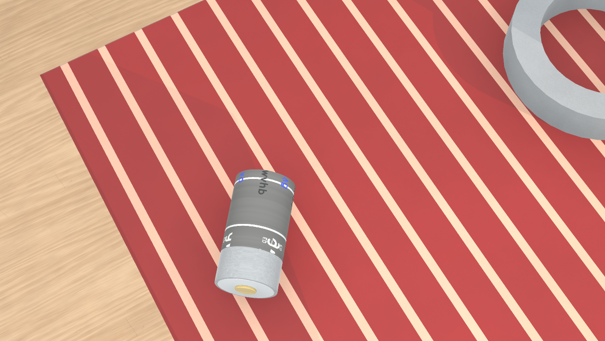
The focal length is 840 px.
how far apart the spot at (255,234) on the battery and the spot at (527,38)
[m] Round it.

approximately 0.2 m

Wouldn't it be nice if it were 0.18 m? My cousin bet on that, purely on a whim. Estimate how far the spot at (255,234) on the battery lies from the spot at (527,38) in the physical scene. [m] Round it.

approximately 0.2 m

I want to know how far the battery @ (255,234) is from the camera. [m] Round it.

approximately 0.43 m

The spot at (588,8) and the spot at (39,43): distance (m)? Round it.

approximately 1.04 m

